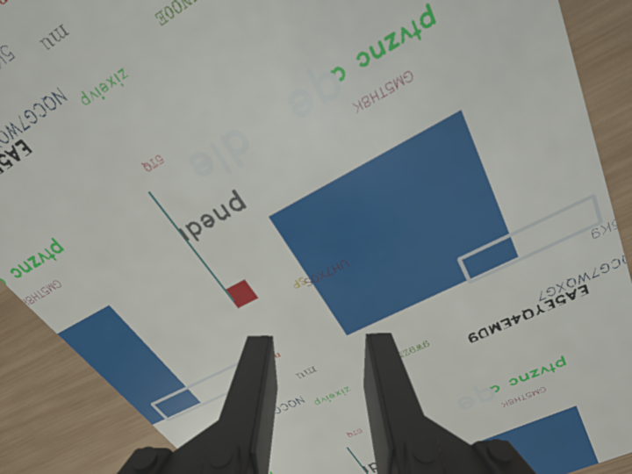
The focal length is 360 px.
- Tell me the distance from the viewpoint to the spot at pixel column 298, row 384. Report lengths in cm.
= 16
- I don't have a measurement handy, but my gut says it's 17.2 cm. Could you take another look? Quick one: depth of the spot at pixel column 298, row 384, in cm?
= 16
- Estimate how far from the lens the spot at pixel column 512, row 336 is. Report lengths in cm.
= 15
